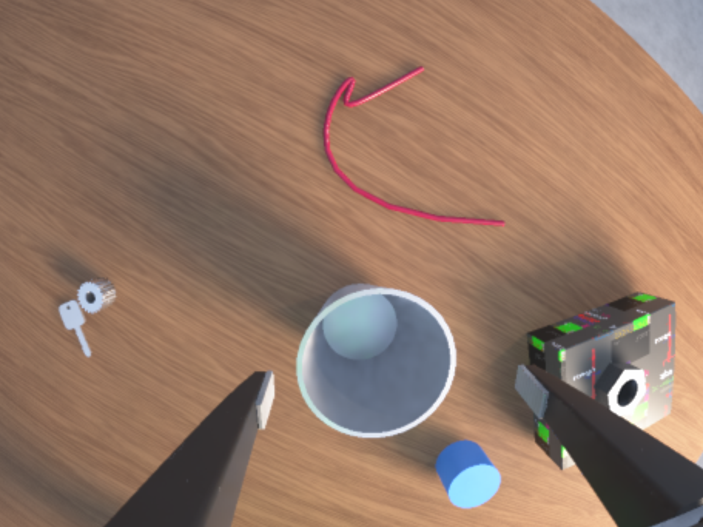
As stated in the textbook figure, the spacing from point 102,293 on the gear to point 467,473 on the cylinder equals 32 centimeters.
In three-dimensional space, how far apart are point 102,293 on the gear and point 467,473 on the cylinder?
32 centimeters
